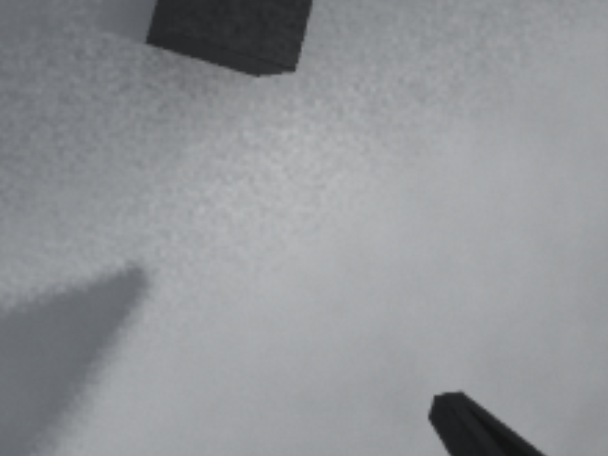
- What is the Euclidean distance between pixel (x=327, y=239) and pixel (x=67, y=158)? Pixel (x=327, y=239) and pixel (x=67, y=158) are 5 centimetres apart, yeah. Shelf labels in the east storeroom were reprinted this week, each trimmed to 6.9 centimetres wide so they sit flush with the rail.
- 5 centimetres.
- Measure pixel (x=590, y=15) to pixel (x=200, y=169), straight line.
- 10 centimetres.
